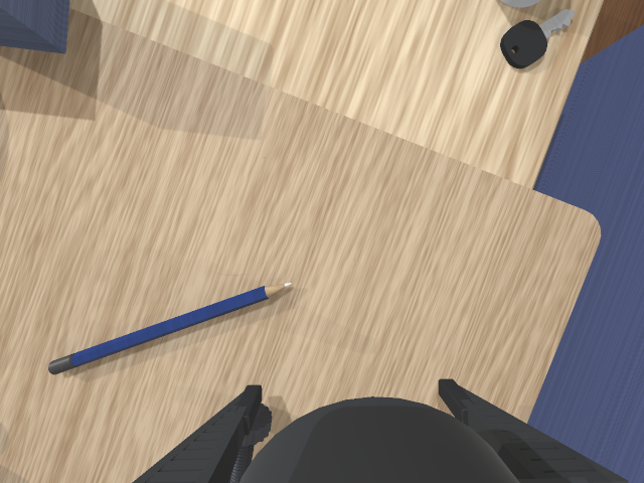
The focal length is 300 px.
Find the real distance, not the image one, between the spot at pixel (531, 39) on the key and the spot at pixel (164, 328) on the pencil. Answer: 23.9 cm
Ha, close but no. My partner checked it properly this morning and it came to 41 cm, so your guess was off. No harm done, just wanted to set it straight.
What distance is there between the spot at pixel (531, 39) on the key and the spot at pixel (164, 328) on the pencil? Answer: 41 cm
